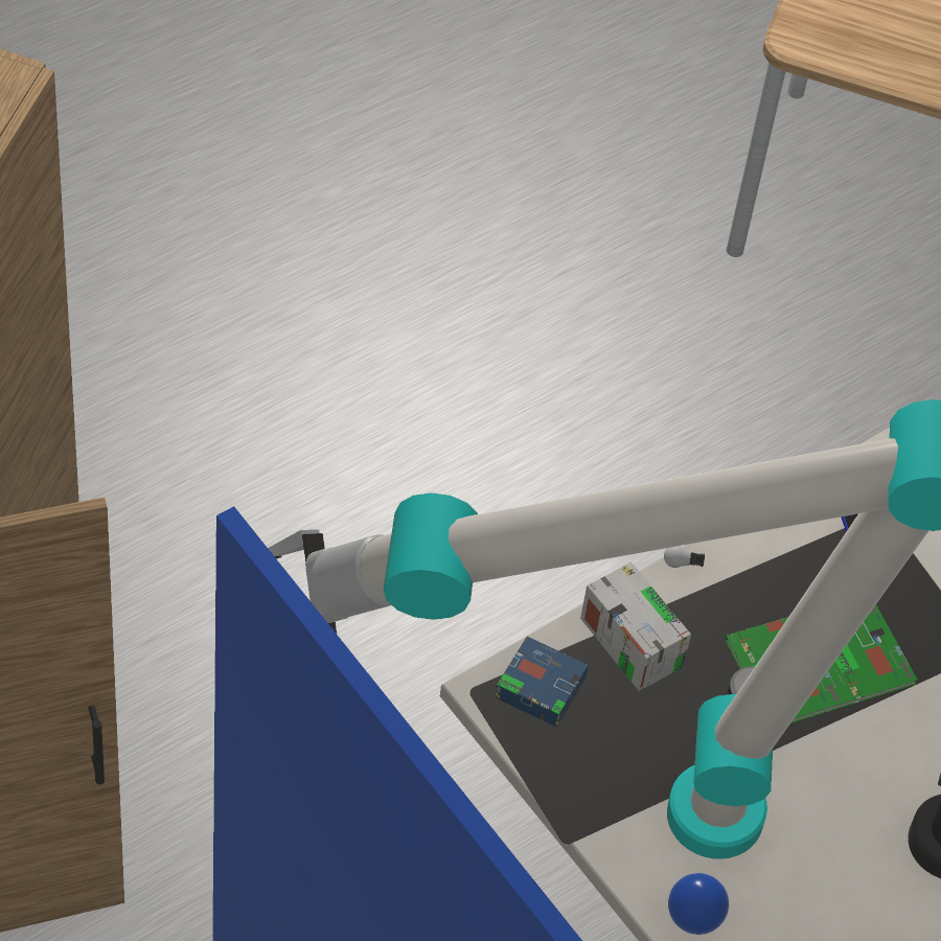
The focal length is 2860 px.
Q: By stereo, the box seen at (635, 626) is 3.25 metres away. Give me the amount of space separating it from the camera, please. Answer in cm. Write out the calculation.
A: Depth ≈ 325.0 cm (as stated)
So the depth is 325.0 cm.
